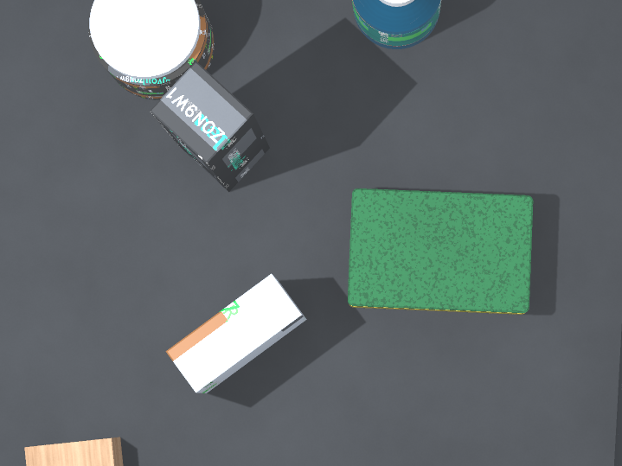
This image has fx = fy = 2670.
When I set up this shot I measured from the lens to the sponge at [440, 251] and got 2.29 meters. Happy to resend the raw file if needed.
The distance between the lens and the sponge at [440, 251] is 2.29 meters.
